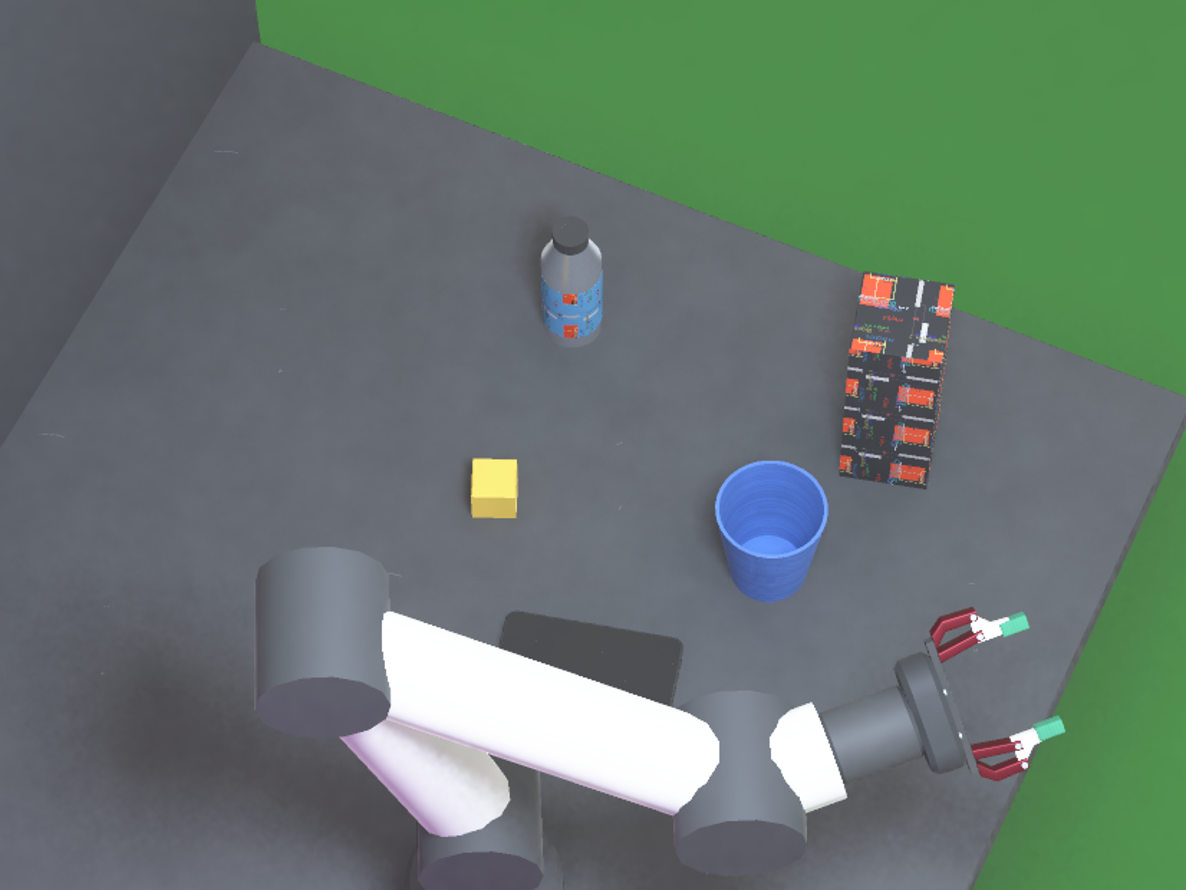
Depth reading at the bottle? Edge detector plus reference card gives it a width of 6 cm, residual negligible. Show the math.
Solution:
Actual size = 6.0 cm (as stated)
Opposite edges: (542, 282), (600, 282)
Size in the image = 600 - 542 = 58 px
Focal length ≈ 4210 px
Depth = focal length × actual size / size in the image = 4210 × 6.0 / 58 = 435.5 cm
